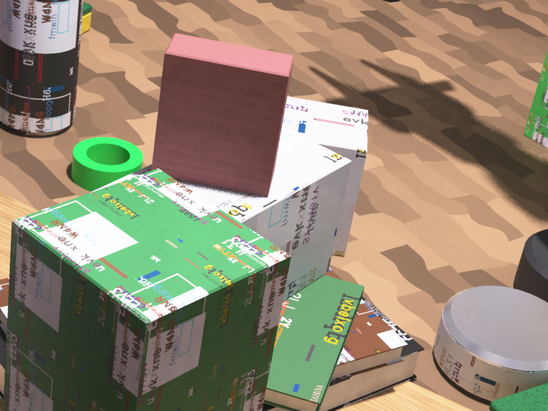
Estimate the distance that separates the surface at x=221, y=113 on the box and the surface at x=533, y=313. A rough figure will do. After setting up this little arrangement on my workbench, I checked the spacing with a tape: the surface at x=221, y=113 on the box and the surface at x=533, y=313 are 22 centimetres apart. Straight line: 22 centimetres.
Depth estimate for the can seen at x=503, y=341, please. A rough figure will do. That's 63 centimetres.
